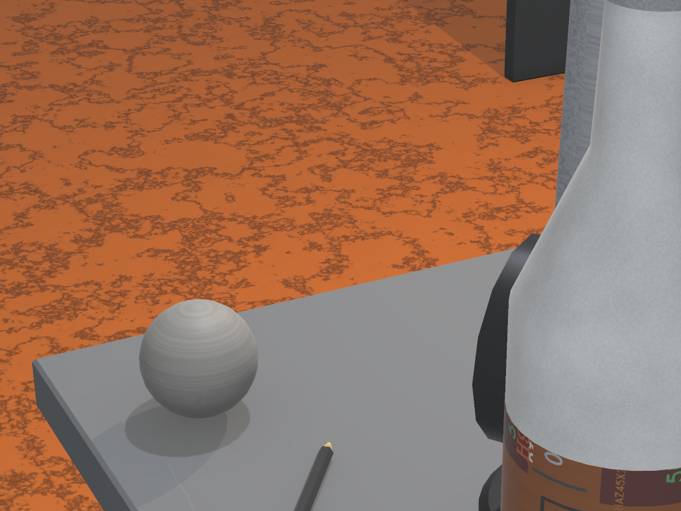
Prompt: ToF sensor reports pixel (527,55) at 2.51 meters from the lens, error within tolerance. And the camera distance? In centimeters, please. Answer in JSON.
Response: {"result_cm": 251}

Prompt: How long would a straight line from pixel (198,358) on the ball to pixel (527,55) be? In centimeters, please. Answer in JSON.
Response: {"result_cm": 198.6}

